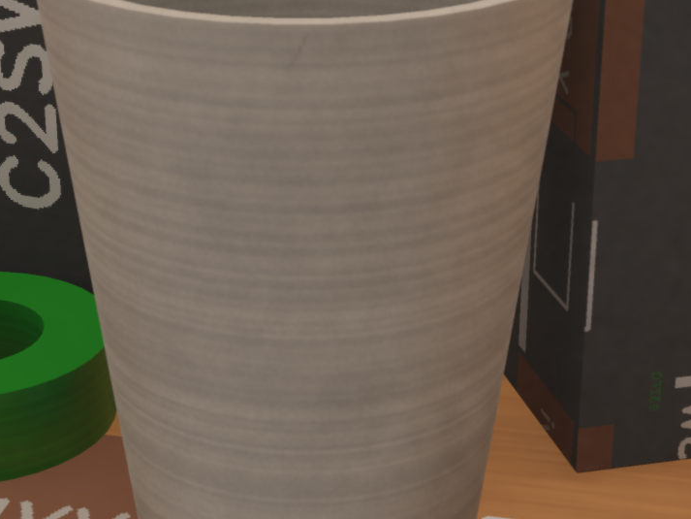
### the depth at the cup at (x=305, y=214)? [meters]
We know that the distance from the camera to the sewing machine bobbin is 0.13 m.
0.28 m.

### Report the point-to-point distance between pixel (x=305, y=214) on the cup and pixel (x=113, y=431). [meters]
0.11 m.

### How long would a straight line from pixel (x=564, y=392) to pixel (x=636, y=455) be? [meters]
0.02 m.

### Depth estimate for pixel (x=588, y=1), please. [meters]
0.33 m.

